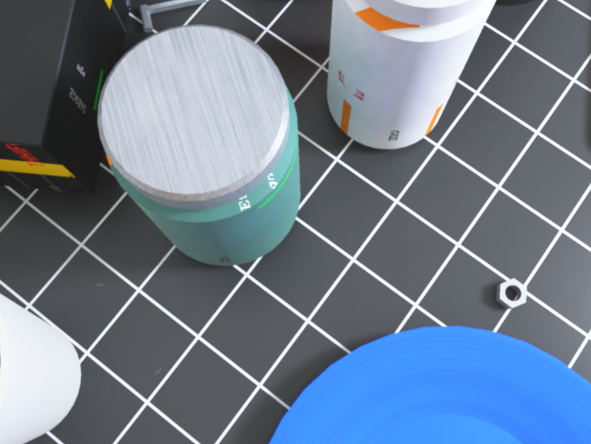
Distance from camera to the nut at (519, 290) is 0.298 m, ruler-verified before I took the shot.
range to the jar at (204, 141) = 0.212 m.
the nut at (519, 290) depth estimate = 0.298 m.
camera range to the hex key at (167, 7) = 0.338 m.
